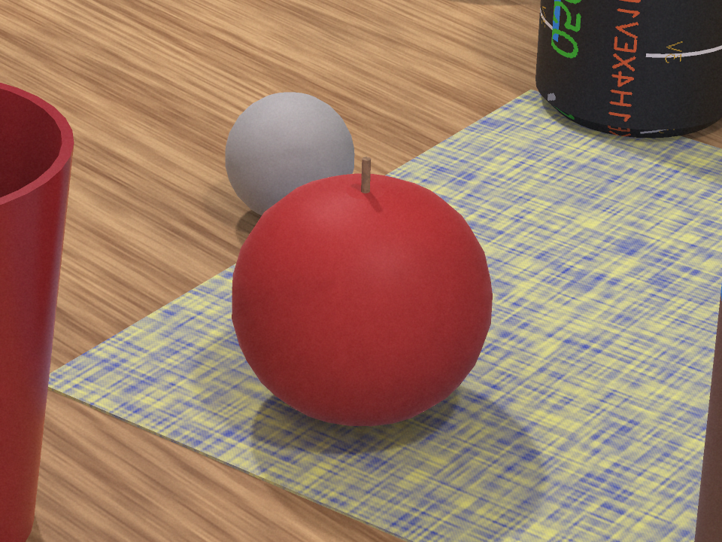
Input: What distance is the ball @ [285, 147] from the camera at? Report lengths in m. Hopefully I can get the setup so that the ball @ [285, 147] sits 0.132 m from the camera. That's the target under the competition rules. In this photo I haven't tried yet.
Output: 0.858
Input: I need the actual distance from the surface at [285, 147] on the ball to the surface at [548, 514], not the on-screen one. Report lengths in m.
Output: 0.18
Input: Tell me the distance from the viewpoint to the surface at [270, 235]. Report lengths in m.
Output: 0.748
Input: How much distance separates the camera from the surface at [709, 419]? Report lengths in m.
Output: 0.626
